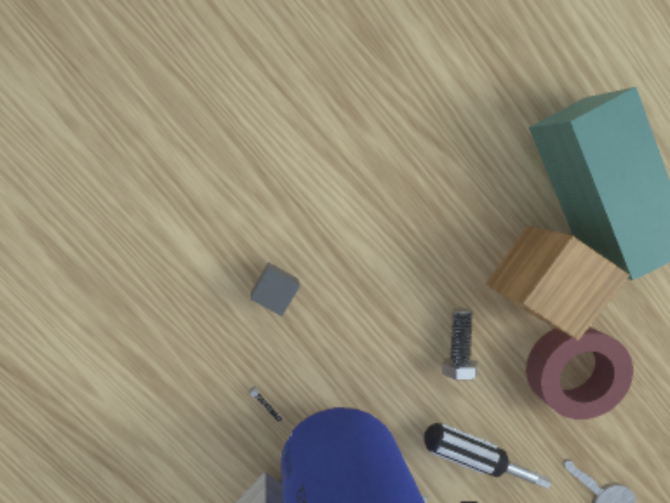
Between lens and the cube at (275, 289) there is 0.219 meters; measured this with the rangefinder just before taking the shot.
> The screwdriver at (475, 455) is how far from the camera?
The depth is 0.245 meters.
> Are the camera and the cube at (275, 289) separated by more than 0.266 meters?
no
